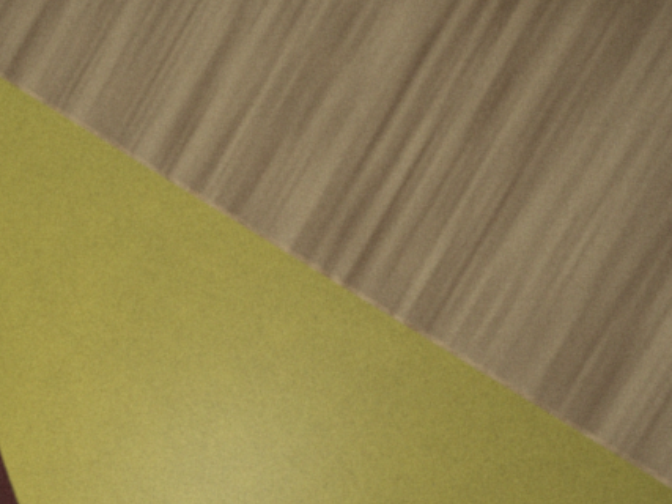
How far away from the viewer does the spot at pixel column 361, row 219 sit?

8.7 in

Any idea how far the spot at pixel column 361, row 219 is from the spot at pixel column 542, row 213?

2.5 in

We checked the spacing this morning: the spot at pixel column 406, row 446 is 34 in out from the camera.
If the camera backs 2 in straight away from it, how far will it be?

36 in

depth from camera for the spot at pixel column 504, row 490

32.4 in

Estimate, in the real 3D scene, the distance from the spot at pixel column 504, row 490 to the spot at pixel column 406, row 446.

5.7 in

